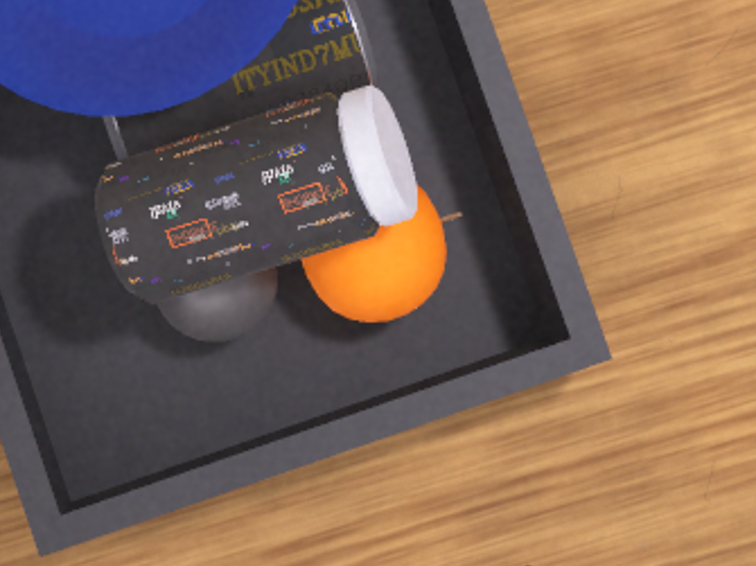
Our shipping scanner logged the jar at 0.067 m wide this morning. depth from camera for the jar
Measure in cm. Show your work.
Physical size ≈ 6.7 cm (from the question)
Edge pixels: (232, 125), (277, 265)
Apparent size = √((277 − 232)² + (265 − 125)²) = 147 px
Focal length ≈ 2290 px
Depth = focal length × physical size ÷ apparent size = 2290 × 6.7 ÷ 147 = 104.4 cm
